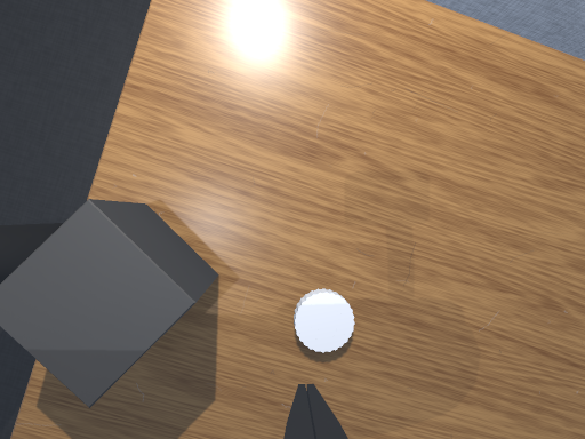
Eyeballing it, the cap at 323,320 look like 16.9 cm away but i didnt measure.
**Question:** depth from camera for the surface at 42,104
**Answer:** 86.4 cm

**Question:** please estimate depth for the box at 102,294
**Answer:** 18.3 cm

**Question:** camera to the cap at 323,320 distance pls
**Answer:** 26.8 cm

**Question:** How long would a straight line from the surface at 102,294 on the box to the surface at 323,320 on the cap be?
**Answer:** 16 cm

